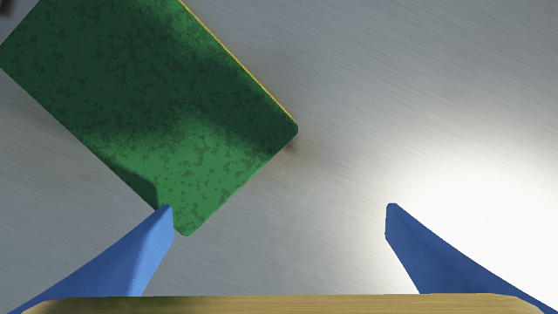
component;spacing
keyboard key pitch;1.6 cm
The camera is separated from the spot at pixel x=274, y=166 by 21 cm.
